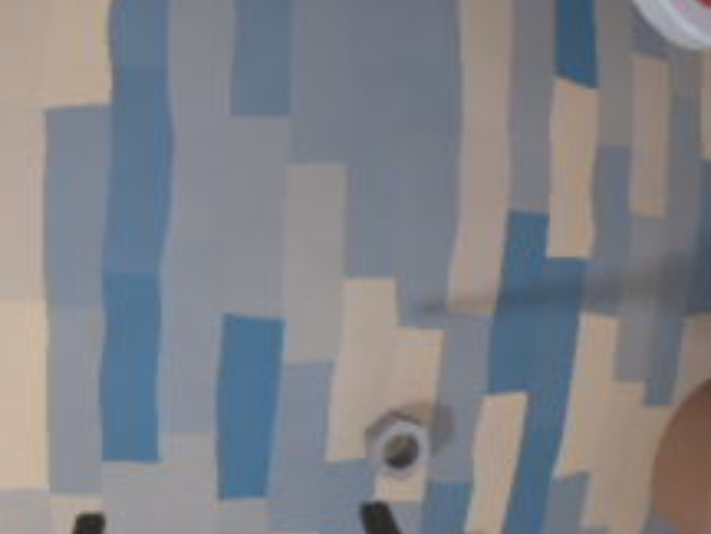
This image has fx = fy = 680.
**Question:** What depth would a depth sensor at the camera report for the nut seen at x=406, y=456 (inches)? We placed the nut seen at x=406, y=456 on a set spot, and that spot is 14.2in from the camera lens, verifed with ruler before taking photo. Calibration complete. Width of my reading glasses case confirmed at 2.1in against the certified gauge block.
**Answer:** 14.2in, as you mentioned.

